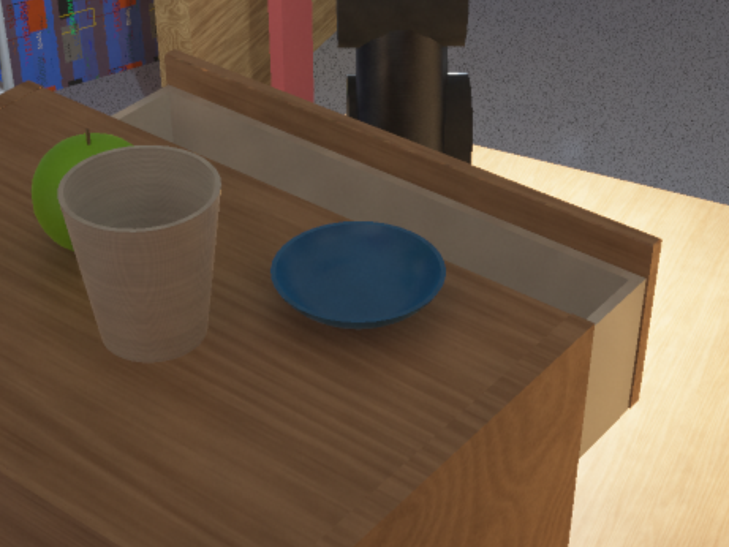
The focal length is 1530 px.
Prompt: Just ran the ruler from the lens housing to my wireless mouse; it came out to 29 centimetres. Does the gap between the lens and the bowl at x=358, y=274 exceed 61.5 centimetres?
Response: Yep

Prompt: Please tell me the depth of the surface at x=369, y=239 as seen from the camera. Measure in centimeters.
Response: 93.6 centimetres

